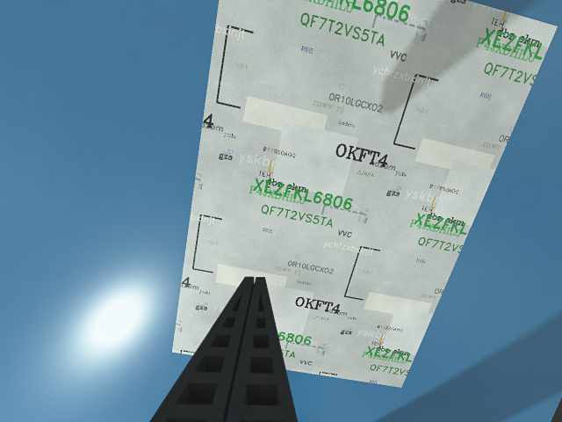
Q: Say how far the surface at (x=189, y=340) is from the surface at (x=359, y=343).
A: 5.8 inches.
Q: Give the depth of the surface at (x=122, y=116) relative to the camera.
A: 6.9 inches.
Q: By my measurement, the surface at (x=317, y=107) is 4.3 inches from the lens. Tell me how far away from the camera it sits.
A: 4.3 inches.
